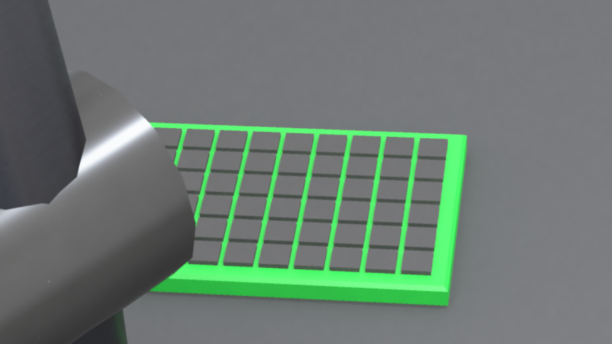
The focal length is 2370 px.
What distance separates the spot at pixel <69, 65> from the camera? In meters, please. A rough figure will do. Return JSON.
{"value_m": 1.4}
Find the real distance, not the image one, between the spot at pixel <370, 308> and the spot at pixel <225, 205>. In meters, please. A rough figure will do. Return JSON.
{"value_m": 0.1}
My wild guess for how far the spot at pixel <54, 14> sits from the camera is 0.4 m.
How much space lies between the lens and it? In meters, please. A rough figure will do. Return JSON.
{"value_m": 1.5}
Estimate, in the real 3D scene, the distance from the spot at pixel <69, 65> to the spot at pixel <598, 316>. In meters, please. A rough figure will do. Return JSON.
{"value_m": 0.4}
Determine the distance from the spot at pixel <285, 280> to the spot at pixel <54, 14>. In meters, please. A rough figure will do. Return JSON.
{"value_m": 0.3}
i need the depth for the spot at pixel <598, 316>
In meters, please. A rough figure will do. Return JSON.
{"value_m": 1.2}
